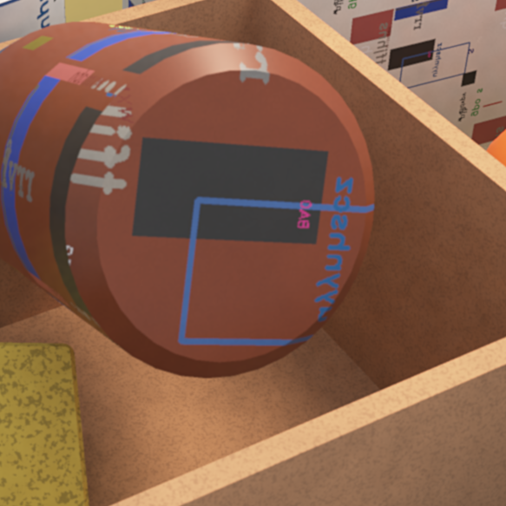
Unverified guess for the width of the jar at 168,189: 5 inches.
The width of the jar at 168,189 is 3 inches.
